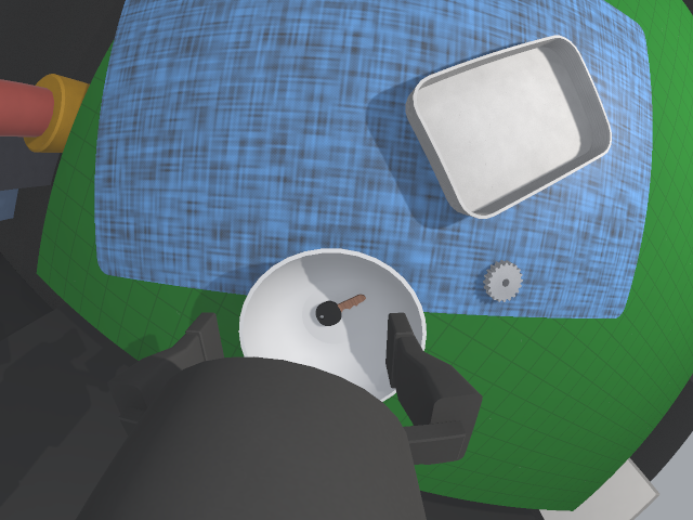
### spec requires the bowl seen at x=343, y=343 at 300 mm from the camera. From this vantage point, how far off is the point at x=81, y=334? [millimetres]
353

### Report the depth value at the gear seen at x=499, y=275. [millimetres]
259

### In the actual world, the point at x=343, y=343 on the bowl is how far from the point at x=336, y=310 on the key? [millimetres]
36

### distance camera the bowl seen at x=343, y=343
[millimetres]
280

